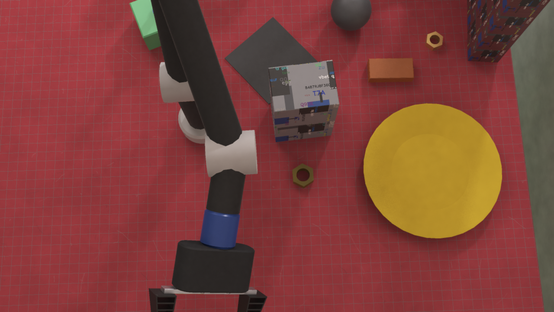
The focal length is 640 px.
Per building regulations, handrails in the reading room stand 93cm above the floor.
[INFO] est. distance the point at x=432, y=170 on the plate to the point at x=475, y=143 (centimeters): 8
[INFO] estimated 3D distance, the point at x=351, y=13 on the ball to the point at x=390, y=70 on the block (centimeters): 11
